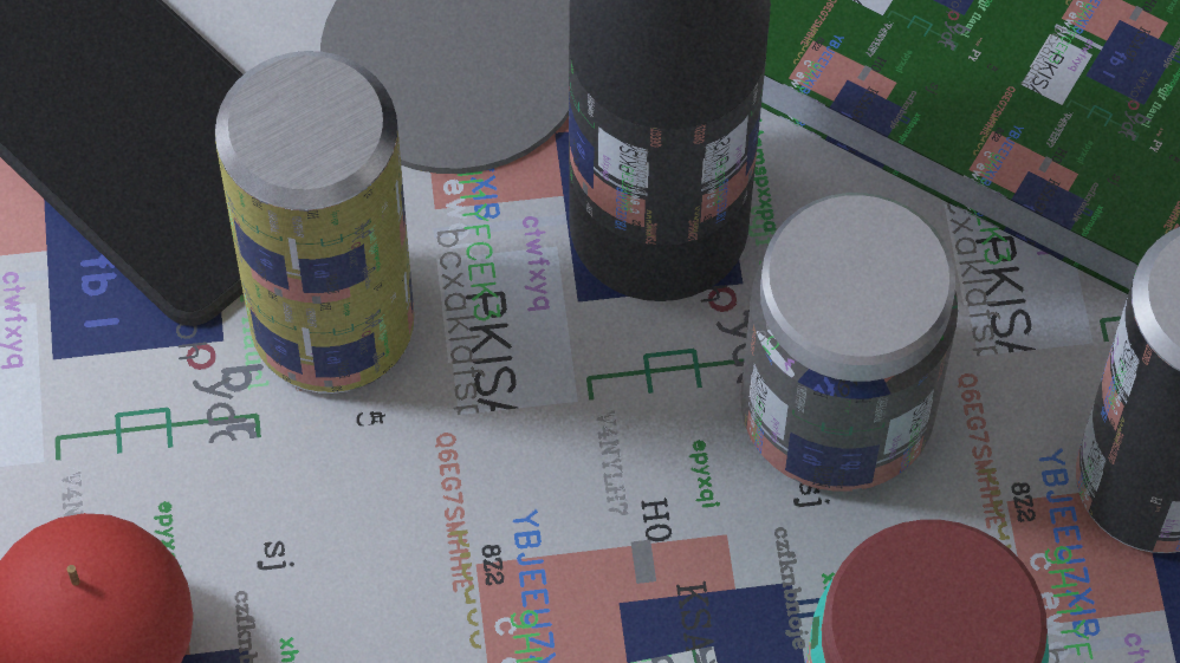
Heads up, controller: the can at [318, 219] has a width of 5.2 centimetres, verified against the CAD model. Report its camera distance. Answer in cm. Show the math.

True size = 5.2 cm (from the question)
Endpoints: (232, 231), (404, 212)
Size in pixels = √((404 − 232)² + (231 − 212)²) = 173 px
Focal length ≈ 3410 px
Distance from the camera = focal length × true size / size in pixels = 3410 × 5.2 / 173 = 102.5 cm
